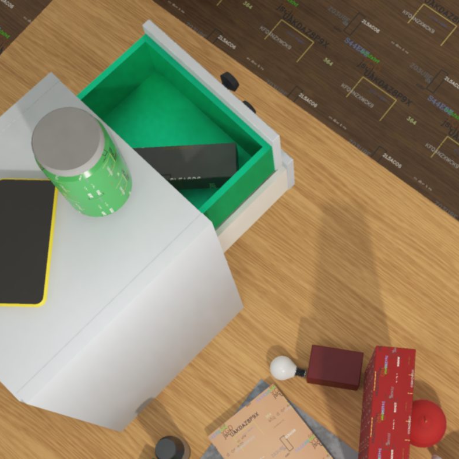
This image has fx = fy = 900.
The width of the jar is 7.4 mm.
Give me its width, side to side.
Roughly 7.4 cm. The 7.4 mm figure must have the wrong number or unit.
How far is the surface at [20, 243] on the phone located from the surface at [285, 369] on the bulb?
55.9 cm
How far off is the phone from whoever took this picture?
101.8 cm
